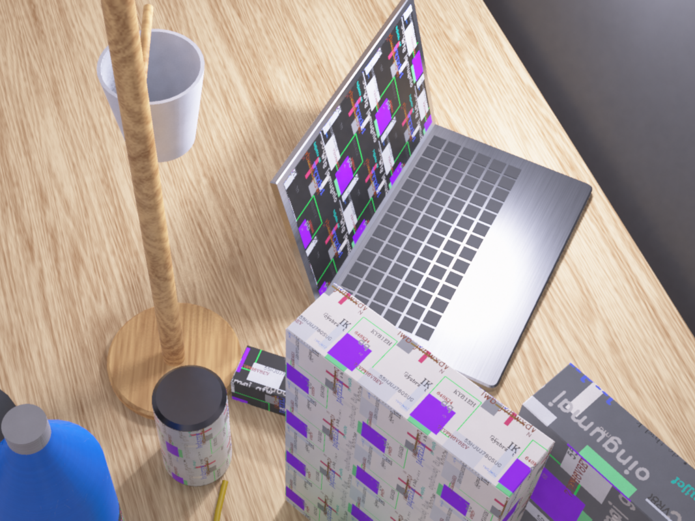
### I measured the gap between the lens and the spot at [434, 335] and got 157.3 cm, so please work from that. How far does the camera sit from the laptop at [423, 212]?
170.3 cm

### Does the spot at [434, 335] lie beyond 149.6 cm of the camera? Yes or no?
yes

